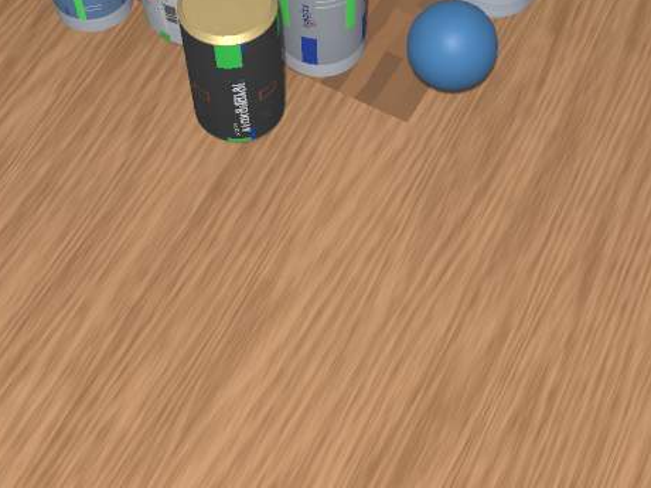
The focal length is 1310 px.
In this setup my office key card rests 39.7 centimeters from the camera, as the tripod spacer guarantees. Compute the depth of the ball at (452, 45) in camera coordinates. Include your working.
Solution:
True size ~ 6.5 cm
Edges: (406, 45), (497, 45)
Apparent size = 497 - 406 = 91 px
Distance from the camera = focal length * true size / apparent size = 1310 * 6.5 / 91 = 93.6 cm
